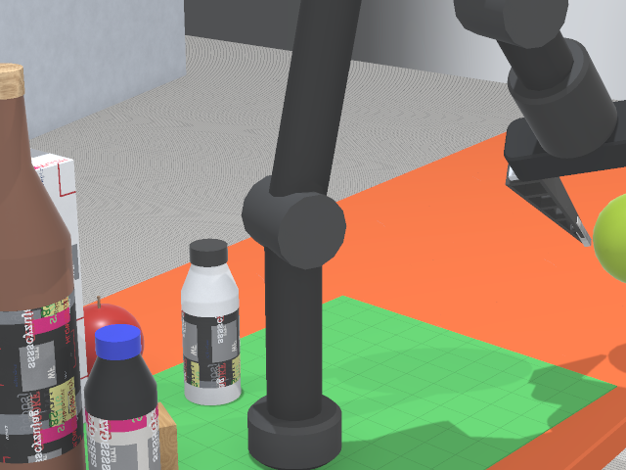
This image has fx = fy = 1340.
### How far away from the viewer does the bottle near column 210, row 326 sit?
104.5 cm.

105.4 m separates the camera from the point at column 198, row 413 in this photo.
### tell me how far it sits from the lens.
That 105.4 m doesn't fit this picture. I'd estimate 105.4 cm.

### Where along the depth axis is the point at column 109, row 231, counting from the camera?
402.1 cm.

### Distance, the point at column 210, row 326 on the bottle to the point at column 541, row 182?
28.1 cm.

